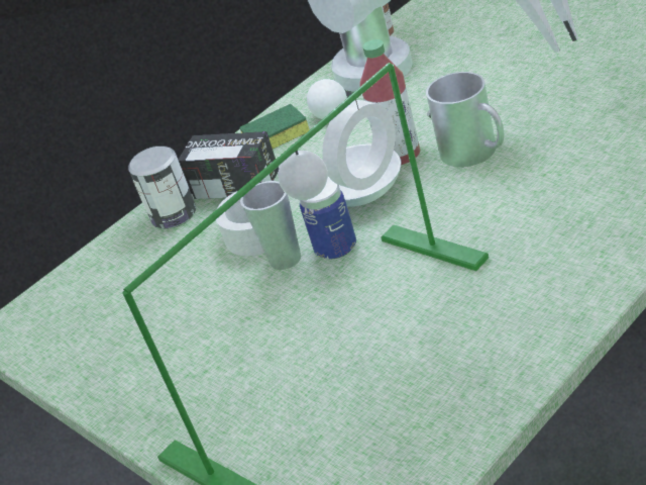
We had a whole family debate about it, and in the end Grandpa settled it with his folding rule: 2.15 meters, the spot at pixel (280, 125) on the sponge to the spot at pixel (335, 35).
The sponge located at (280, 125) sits 1.79 meters from the camera.
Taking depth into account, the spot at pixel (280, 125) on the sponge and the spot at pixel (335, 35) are 2.15 meters apart.
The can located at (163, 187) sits 1.63 meters from the camera.
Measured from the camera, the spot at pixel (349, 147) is 1.67 meters away.
